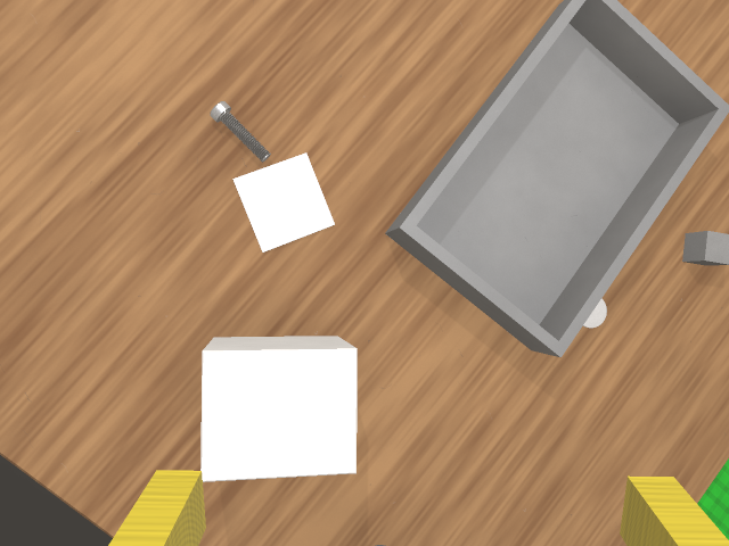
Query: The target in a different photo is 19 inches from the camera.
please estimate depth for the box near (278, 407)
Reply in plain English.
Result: Estimated at 10.9 inches.
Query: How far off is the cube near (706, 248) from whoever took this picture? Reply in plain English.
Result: The camera is 15.2 inches from the cube near (706, 248).
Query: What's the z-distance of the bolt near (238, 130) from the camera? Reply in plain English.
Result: It's roughly 13.4 inches from the lens.
